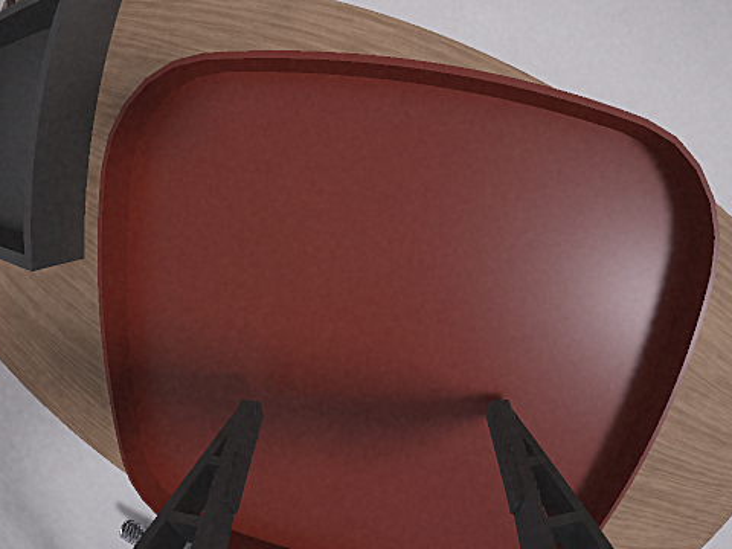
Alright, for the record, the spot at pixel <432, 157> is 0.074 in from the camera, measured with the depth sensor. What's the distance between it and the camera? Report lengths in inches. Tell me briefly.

I think there's been a mix-up: it looks like 4.5 in, not 0.074 in.

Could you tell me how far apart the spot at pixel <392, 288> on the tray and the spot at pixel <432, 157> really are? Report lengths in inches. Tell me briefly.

It comes to 1.7 in.

